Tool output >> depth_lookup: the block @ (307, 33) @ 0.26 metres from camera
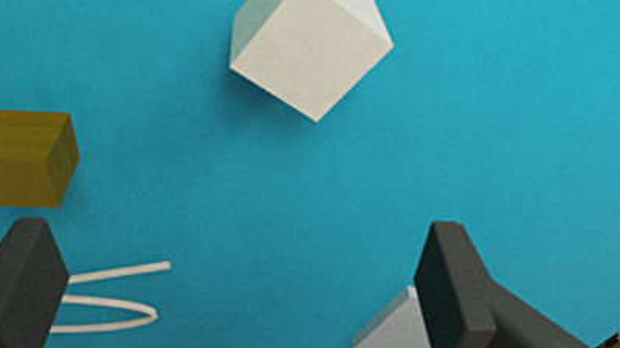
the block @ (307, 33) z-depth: 0.26 metres
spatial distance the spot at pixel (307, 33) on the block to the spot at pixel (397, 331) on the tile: 0.415 metres
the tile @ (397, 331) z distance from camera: 0.576 metres
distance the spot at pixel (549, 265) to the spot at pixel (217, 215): 0.342 metres
